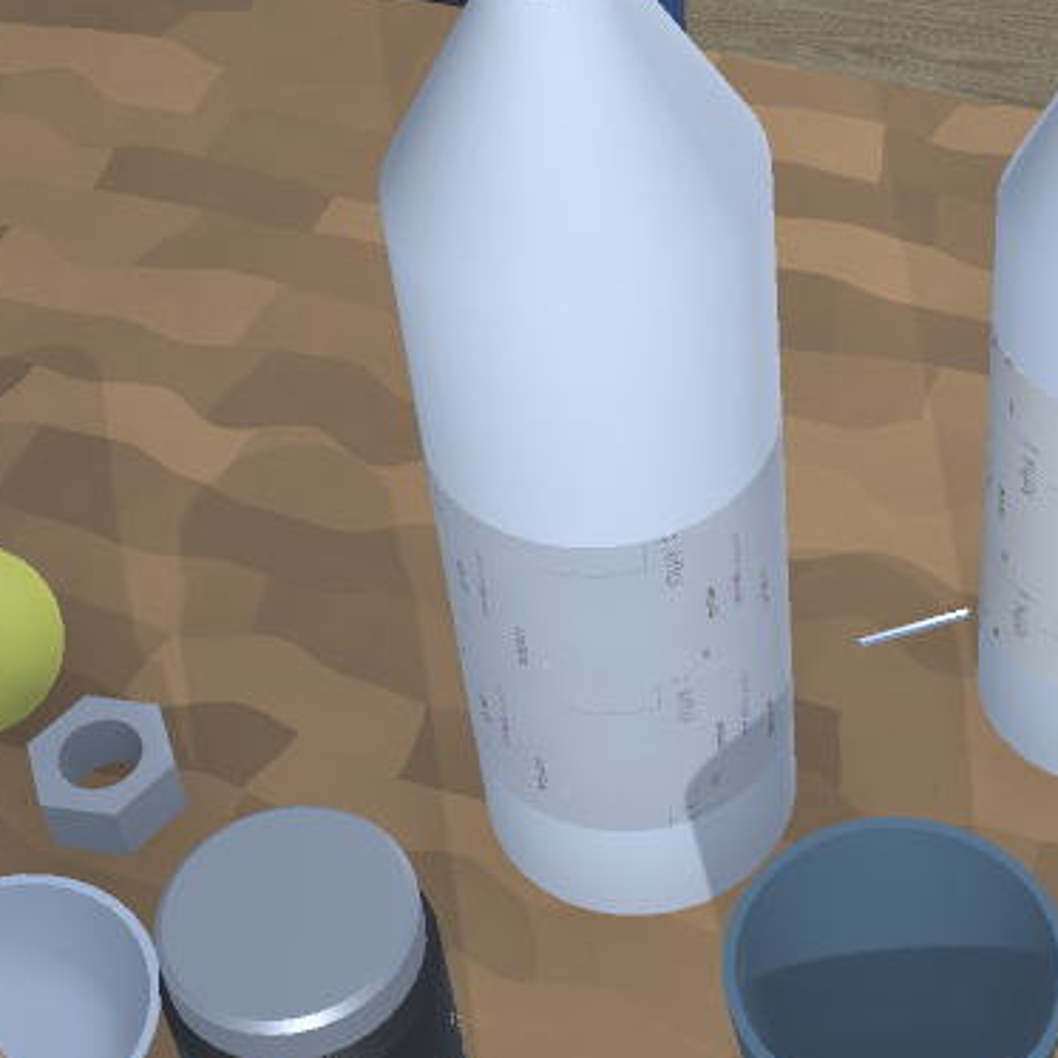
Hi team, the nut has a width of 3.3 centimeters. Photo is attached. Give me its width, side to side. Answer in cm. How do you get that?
Real size = 3.3 cm (given)
Answer: 3.3 cm
